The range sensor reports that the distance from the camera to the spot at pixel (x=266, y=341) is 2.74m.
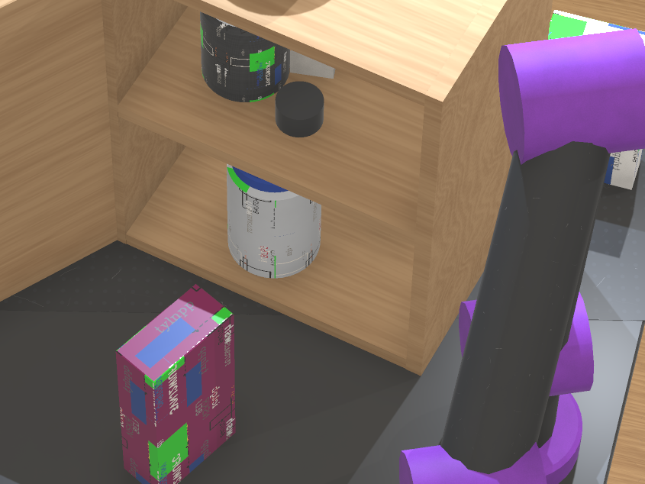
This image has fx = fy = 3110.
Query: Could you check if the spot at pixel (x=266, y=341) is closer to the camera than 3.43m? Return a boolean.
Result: true
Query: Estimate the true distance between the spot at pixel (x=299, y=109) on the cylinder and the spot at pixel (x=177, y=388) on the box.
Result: approximately 0.26m
